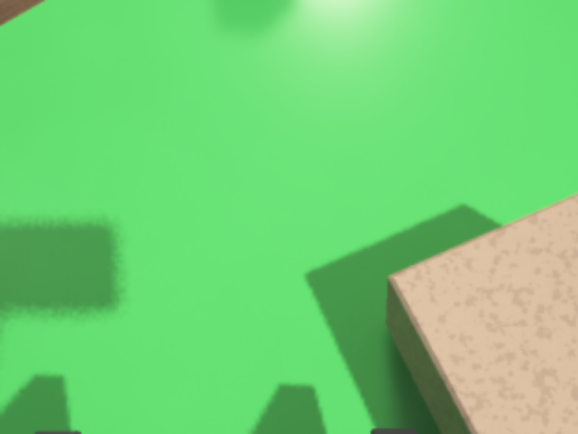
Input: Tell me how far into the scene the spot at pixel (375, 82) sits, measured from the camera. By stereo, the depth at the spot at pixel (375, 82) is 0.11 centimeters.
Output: It looks closer to 17.6 centimeters, so I'd double-check that 0.11 centimeters.
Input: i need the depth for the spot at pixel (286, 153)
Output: Estimated at 17 centimeters.
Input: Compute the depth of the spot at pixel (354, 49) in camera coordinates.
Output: Roughly 18.3 centimeters from the viewpoint.
